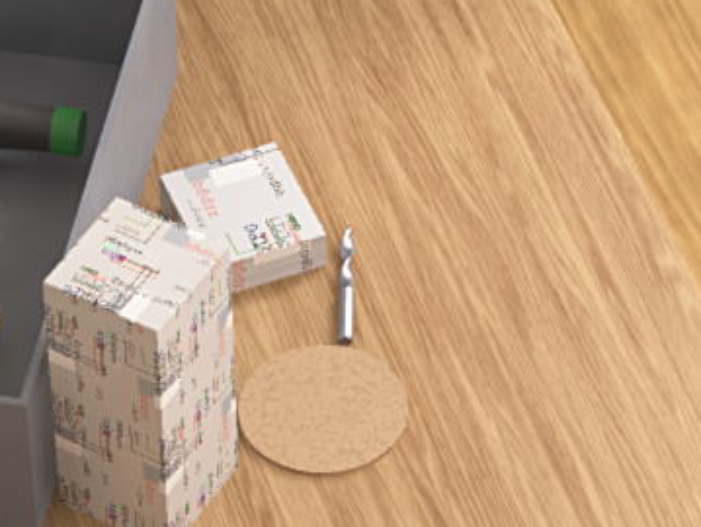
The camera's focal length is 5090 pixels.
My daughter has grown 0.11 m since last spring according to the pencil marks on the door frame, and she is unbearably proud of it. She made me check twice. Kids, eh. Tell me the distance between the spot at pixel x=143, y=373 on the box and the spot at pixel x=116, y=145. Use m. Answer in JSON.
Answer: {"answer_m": 0.24}
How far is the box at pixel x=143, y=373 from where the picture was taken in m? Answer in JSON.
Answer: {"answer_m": 2.88}
